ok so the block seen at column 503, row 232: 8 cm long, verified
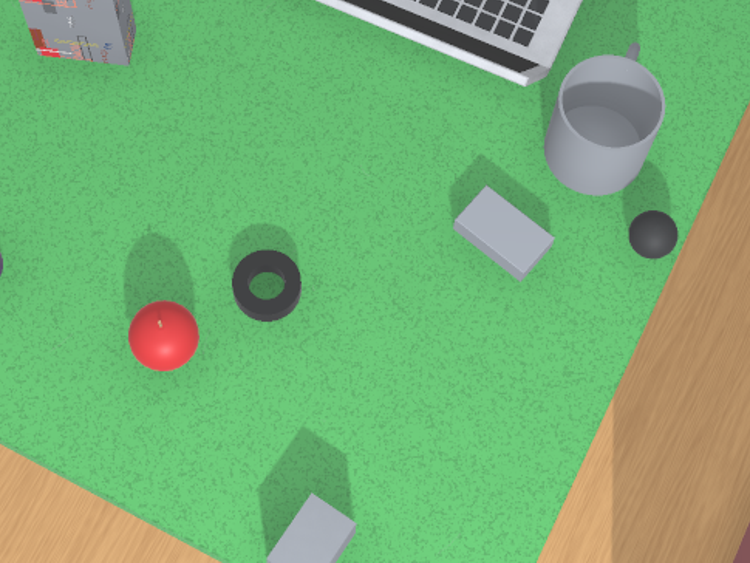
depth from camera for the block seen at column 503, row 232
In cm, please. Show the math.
True span ≈ 8.0 cm, as given
Opposite edges: (469, 206), (538, 260)
Span in the image = √((538 − 469)² + (260 − 206)²) = 88 px
Focal length ≈ 1570 px
Distance = focal length × true span ÷ span in the image = 1570 × 8.0 ÷ 88 = 142.7 cm
